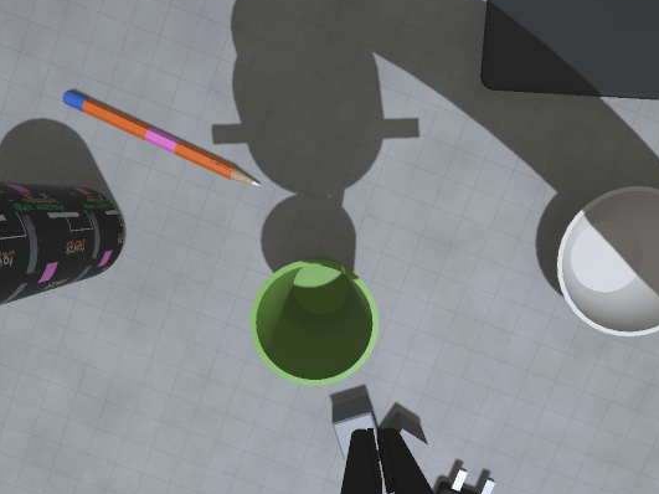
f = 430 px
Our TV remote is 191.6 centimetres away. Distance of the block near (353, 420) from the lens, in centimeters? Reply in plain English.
Depth: 29.2 centimetres.
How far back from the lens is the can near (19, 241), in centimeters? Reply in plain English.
20.6 centimetres or so.
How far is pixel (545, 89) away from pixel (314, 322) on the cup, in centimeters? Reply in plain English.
Straight line: 22.4 centimetres.
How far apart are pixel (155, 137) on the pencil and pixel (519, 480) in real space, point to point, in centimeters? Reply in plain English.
Around 36.6 centimetres, point to point.
